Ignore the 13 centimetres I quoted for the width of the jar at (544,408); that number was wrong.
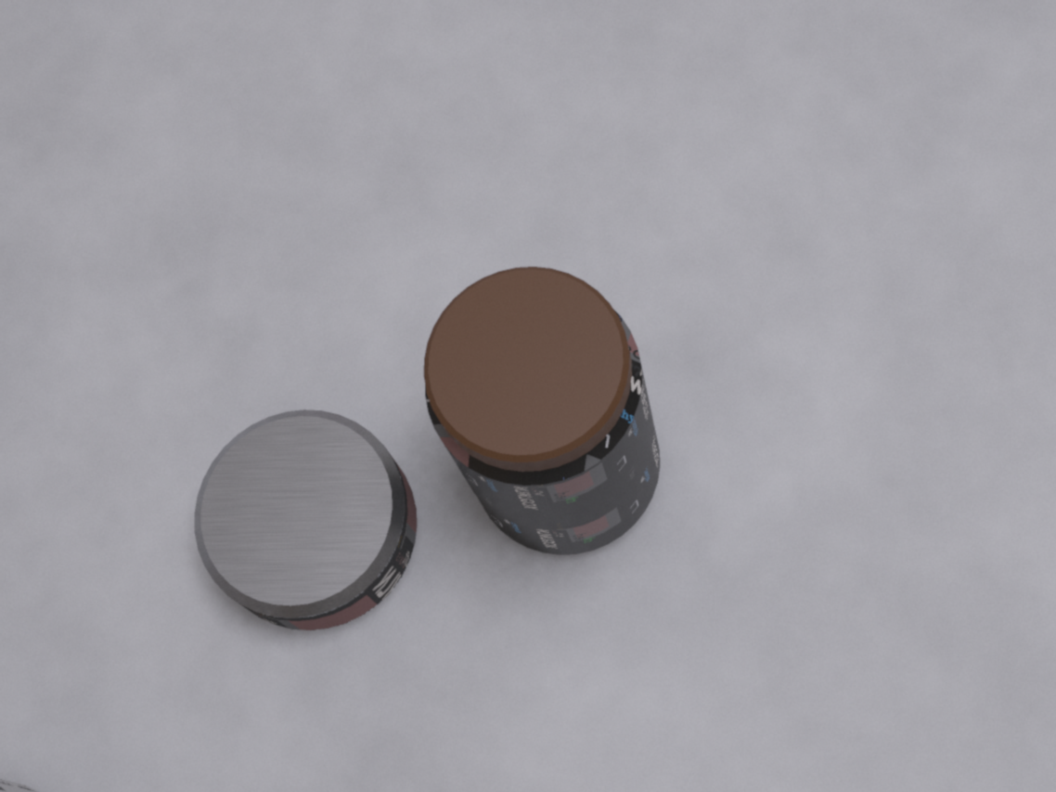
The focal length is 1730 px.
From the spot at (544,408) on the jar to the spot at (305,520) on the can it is 14.4 centimetres.
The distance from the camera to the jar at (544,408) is 58.4 centimetres.
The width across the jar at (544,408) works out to 7.4 centimetres.
